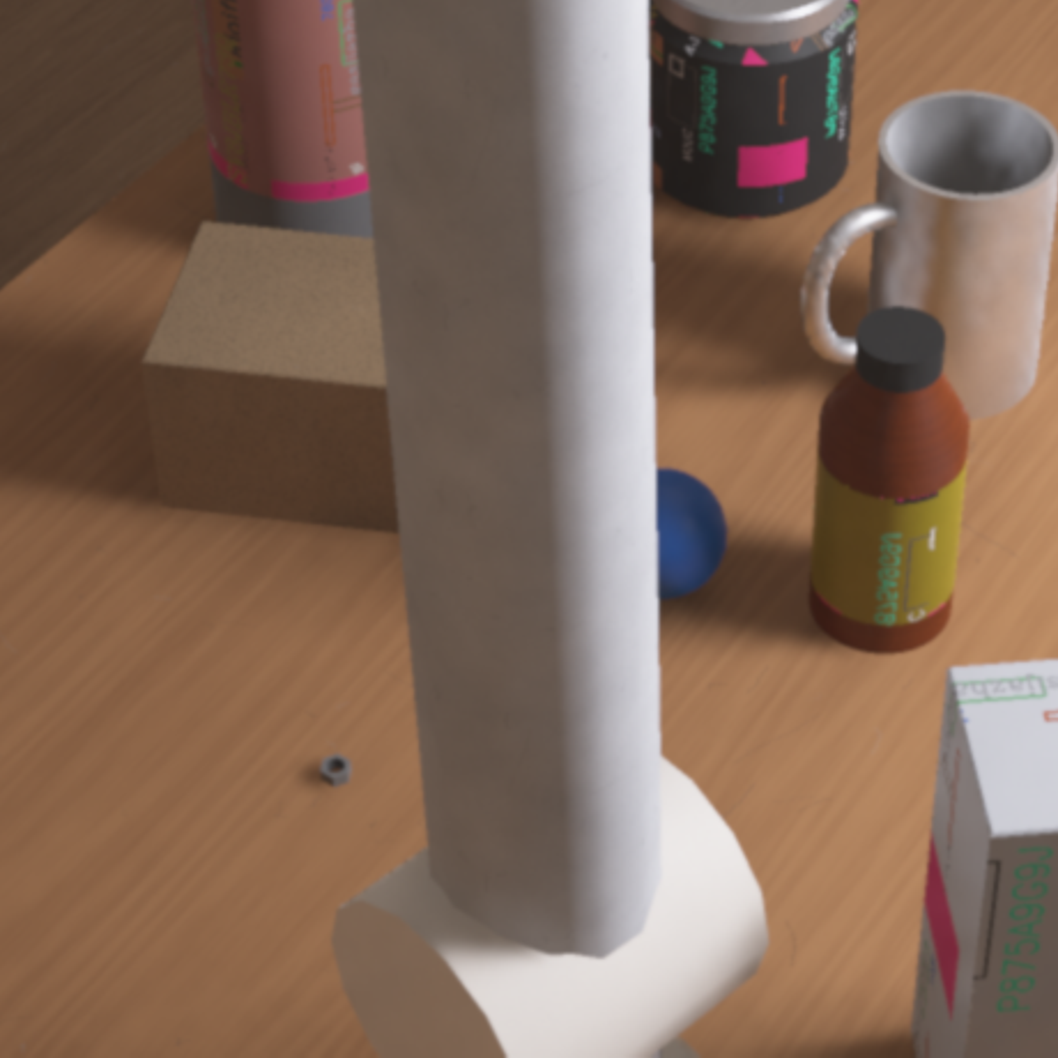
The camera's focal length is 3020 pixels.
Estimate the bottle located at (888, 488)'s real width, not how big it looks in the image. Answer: around 5 centimetres
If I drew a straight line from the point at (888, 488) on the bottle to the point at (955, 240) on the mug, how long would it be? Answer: around 13 centimetres
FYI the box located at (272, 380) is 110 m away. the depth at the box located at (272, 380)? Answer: I think there's been a mix-up: it looks like 108.6 centimetres, not 110 m.
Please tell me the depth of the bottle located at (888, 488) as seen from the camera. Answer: around 102.6 centimetres
